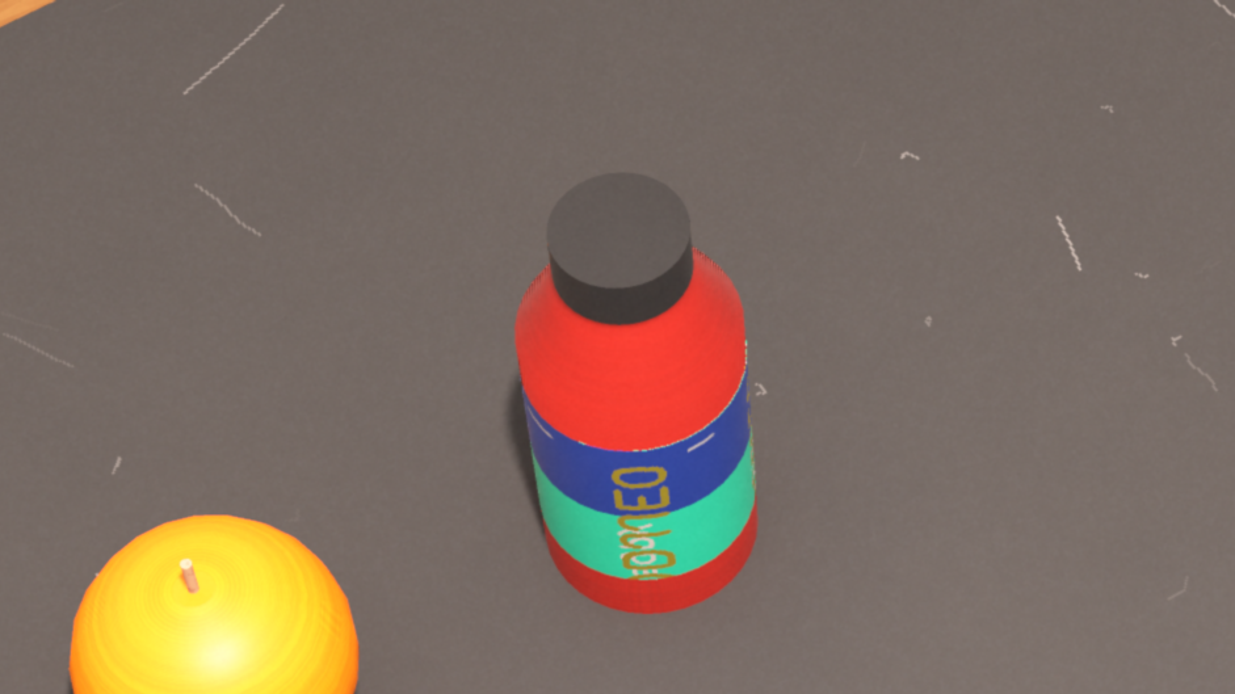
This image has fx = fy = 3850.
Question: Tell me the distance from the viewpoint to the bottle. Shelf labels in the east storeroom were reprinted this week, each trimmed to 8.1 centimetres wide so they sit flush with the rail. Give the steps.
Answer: Actual span ≈ 4.8 cm
Edges: (524, 402), (748, 383)
Apparent span = √((748 - 524)² + (402 - 383)²) = 225 px
Distance = focal length · actual span / apparent span = 3850 · 4.8 / 225 = 82.1 cm
